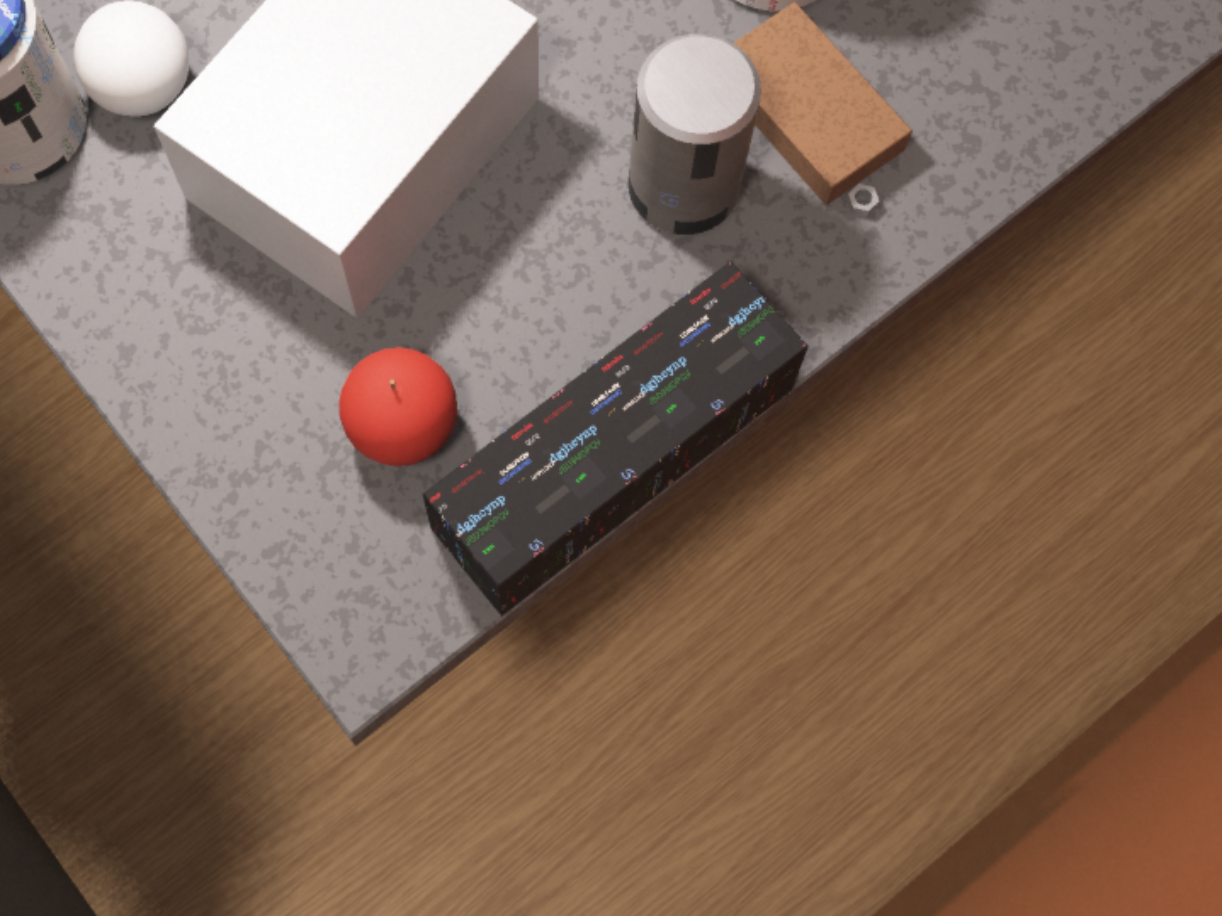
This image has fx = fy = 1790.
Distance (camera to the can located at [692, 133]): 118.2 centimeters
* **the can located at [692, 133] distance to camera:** 118.2 centimeters
